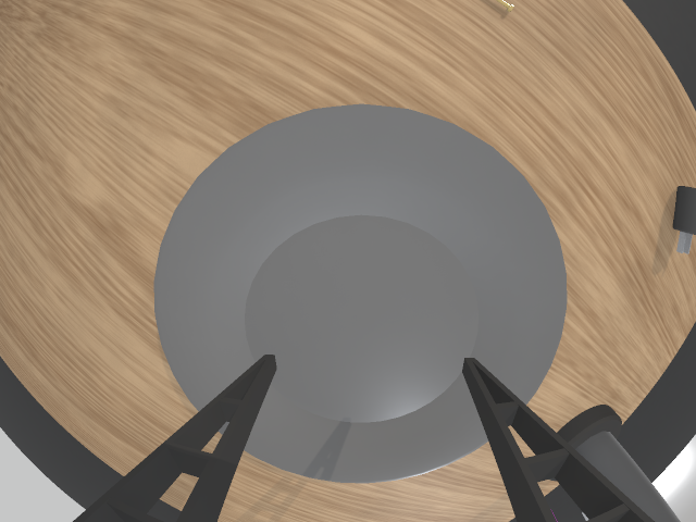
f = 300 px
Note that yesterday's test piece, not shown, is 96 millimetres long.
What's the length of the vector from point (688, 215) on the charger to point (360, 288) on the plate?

247 millimetres

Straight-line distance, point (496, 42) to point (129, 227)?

232 millimetres

